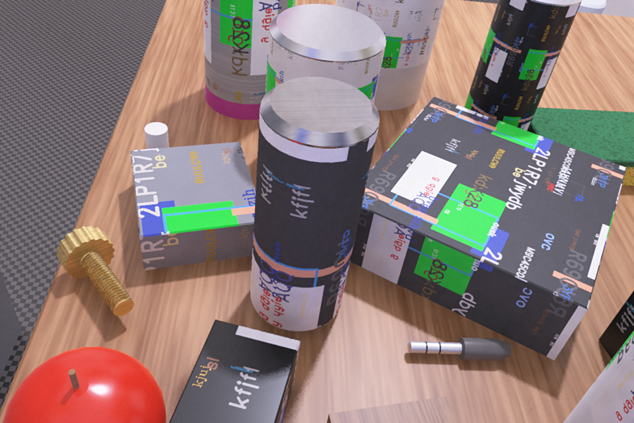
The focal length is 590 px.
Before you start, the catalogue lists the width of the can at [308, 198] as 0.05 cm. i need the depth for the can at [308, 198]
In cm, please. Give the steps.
0.05 cm can't be right, so I'll go by the picture.
Actual size: about 5.0 cm
Edge pixels: (256, 193), (359, 215)
Apparent size = sqrt((359 - 256)^2 + (215 - 193)^2) = 105 px
Depth = focal length * actual size / apparent size = 590 * 5.0 / 105 = 28.1 cm
